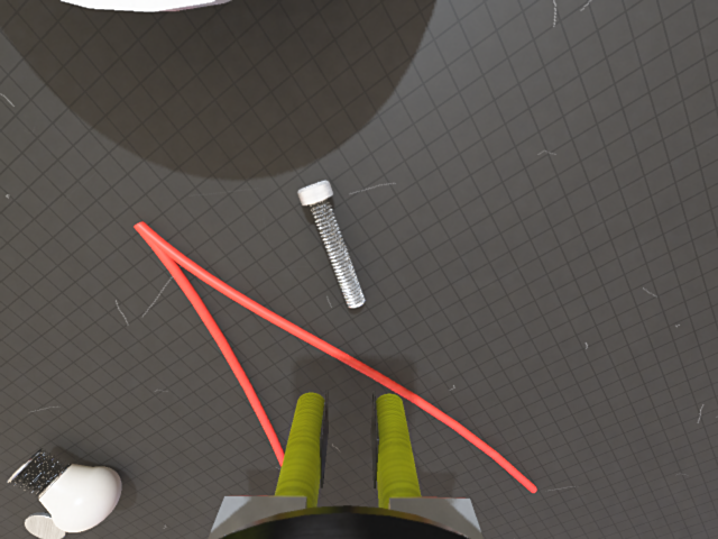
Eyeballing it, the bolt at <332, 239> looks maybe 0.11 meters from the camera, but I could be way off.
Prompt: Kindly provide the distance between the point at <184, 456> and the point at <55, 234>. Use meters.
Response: From the point at <184, 456> to the point at <55, 234> it is 0.131 metres.

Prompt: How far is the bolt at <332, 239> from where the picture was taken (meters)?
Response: The z-distance from the camera to the bolt at <332, 239> is 0.119 metres.

